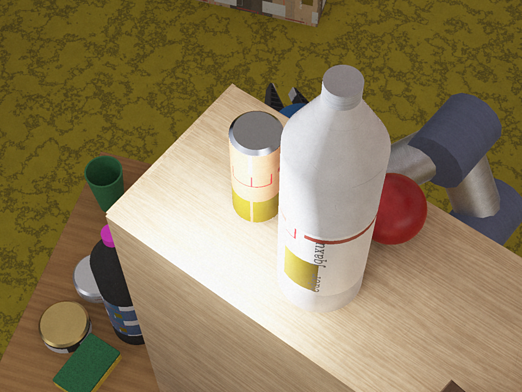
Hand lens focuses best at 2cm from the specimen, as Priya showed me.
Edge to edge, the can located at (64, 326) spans 8.5cm.
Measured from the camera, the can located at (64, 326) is 144.2cm away.
